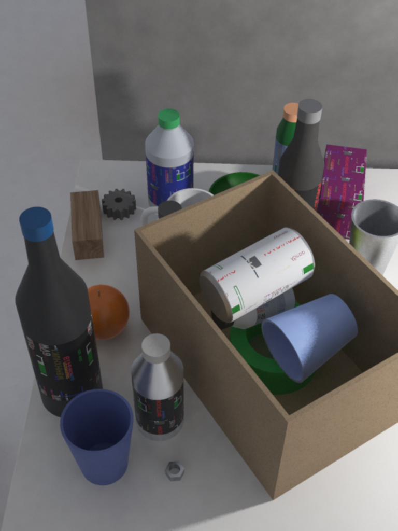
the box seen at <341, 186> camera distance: 107.7 centimetres
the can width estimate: 6.5 centimetres
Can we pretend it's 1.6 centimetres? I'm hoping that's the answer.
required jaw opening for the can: 6.5 centimetres
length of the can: 13.3 centimetres
